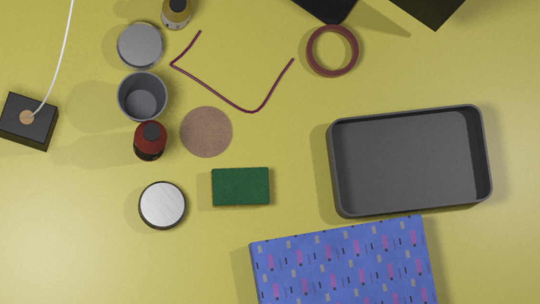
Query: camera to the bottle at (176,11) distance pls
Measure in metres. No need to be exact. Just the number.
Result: 2.9
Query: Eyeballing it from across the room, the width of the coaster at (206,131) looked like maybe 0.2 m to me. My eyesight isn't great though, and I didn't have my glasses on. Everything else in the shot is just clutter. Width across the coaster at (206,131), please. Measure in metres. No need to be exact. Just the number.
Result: 0.1
